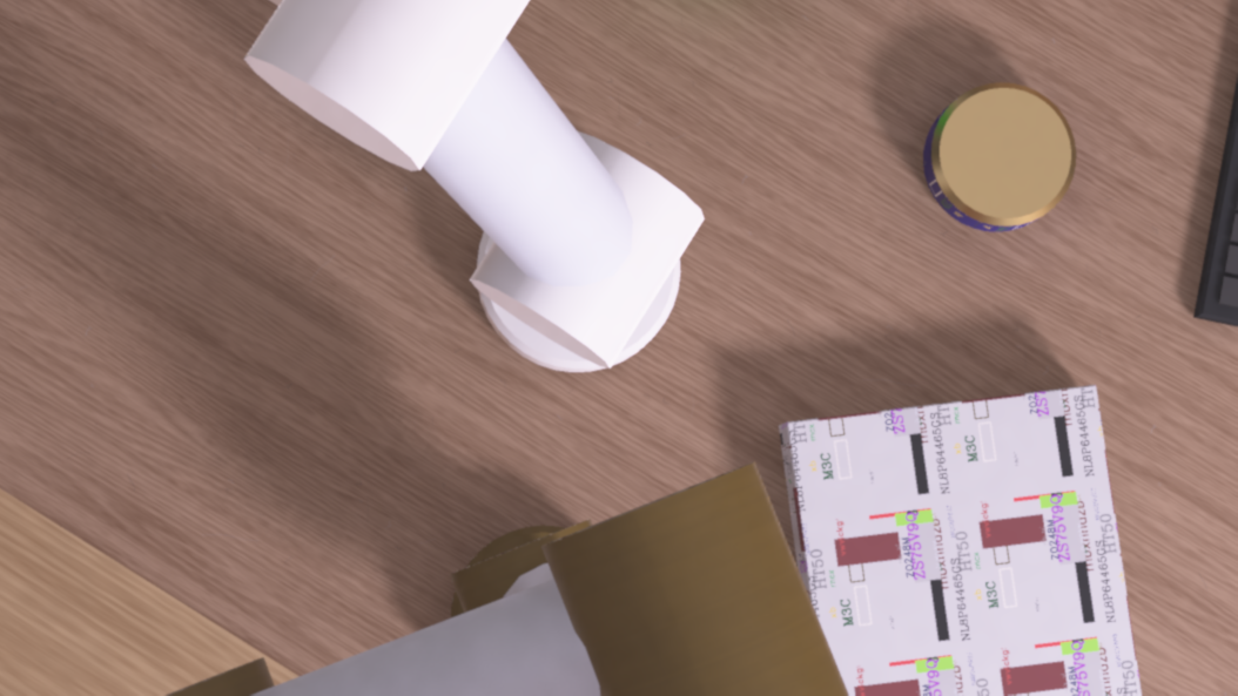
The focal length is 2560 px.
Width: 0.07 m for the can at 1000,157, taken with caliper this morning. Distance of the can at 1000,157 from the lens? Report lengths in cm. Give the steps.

True size = 7.0 cm (as stated)
Edges: (930, 191), (1067, 122)
Size in the image = √((1067 - 930)² + (191 - 122)²) = 153 px
Depth = focal length × true size / size in the image = 2560 × 7.0 / 153 = 117.1 cm
